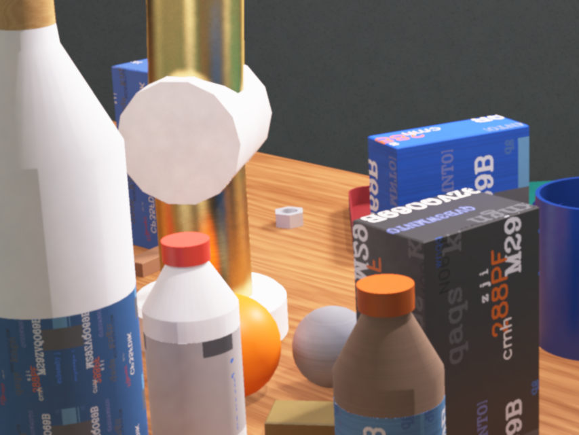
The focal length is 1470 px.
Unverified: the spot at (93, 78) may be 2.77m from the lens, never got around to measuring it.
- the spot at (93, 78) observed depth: 3.611m
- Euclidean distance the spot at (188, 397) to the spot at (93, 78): 2.78m
